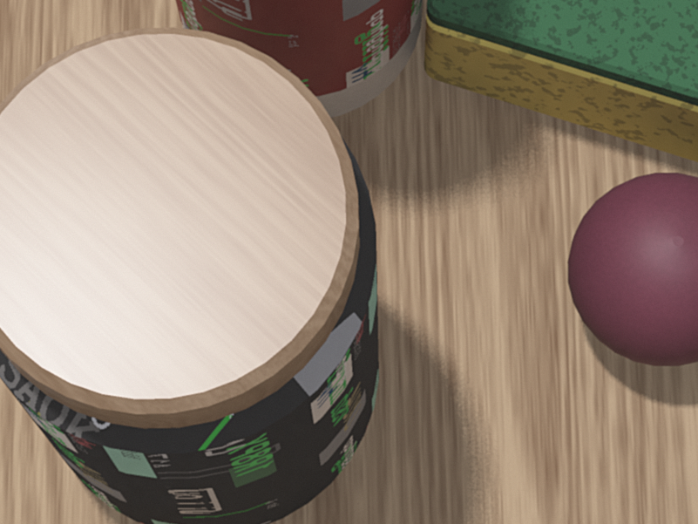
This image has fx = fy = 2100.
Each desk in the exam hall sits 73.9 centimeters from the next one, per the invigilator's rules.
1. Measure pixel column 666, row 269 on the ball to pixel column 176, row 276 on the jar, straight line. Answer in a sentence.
The straight-line distance between pixel column 666, row 269 on the ball and pixel column 176, row 276 on the jar is 11.8 centimeters.
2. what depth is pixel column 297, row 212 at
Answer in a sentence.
In camera coordinates, pixel column 297, row 212 has a depth of 34 centimeters.
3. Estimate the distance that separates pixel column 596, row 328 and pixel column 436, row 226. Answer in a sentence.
The direct distance between pixel column 596, row 328 and pixel column 436, row 226 works out to 4.8 centimeters.
